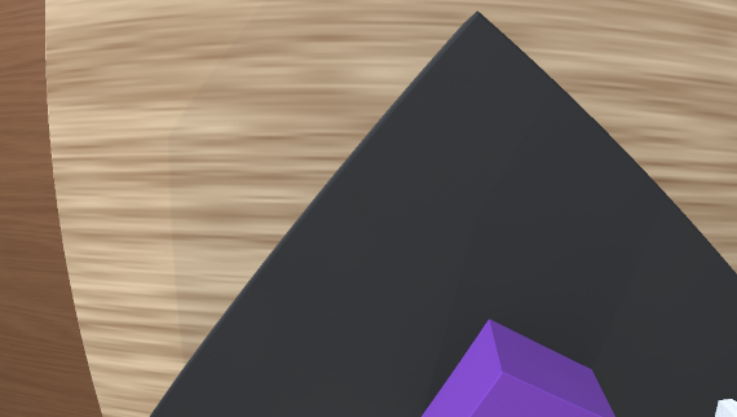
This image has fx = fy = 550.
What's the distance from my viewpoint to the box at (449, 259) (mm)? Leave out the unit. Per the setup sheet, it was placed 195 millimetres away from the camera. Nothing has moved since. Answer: 195
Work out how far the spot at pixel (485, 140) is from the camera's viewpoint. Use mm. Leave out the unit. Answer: 183
